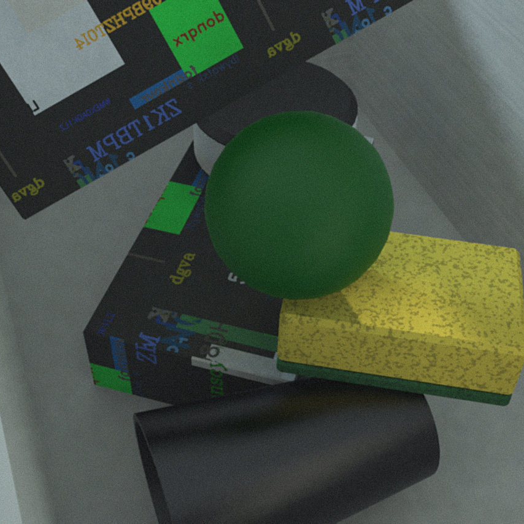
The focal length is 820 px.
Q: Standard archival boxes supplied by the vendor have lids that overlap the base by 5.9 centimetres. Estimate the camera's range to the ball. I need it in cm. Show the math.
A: Physical size ~ 6.4 cm
Edge pixels: (209, 234), (388, 175)
Apparent size = sqrt((388 - 209)**2 + (234 - 175)**2) = 188 px
Distance = focal length * physical size / apparent size = 820 * 6.4 / 188 = 27.9 cm
